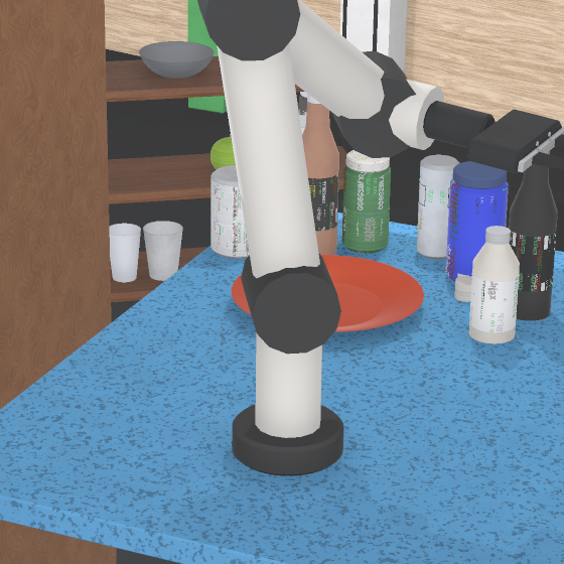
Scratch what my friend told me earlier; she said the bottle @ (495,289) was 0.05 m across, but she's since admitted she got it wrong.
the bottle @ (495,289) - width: 0.06 m
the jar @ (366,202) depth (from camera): 2.74 m
